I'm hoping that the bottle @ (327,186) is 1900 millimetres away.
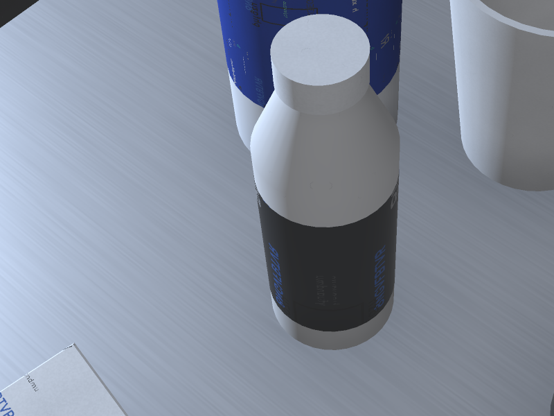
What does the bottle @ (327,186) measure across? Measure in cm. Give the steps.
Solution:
Distance ≈ 34.7 cm
Opposite edges: (254, 179), (398, 184)
Span in the image = sqrt((398 - 254)^2 + (184 - 179)^2) = 144 px
Focal length ≈ 1030 px
Physical span = distance * span in the image / focal length = 34.7 * 144 / 1030 = 4.9 cm
